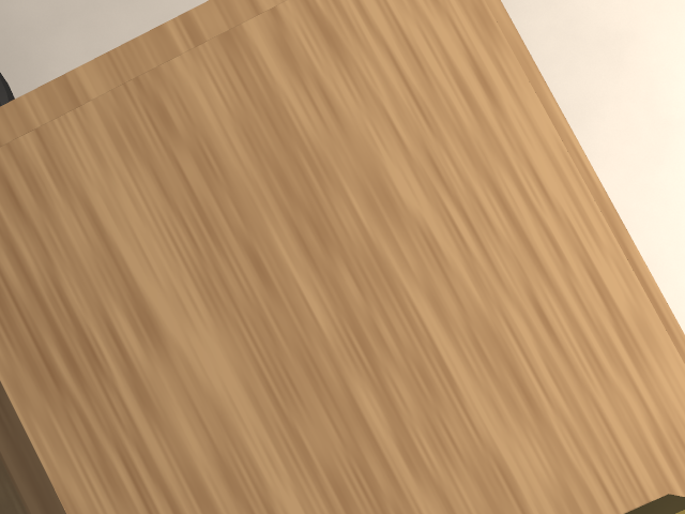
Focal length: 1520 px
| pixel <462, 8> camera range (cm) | 42.9 |
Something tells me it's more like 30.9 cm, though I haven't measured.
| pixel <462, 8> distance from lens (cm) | 42.9 |
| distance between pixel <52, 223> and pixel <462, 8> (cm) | 13 |
